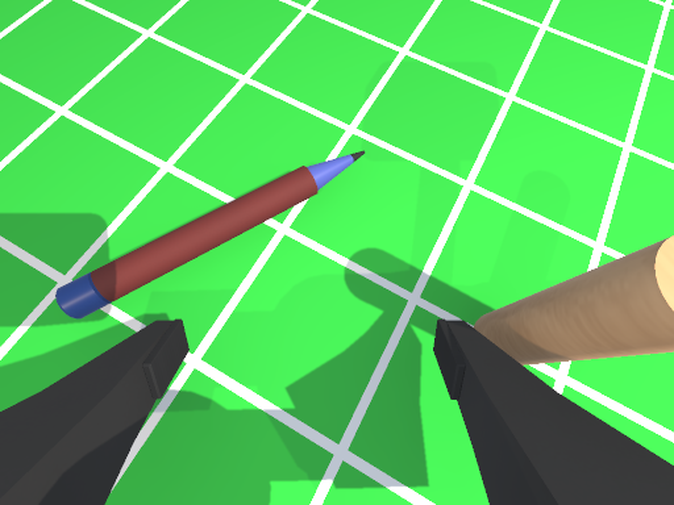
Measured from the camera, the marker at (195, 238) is 0.124 meters away.
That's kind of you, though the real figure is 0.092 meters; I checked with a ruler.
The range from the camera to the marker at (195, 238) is 0.092 meters.
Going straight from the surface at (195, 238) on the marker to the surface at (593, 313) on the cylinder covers 0.088 meters.
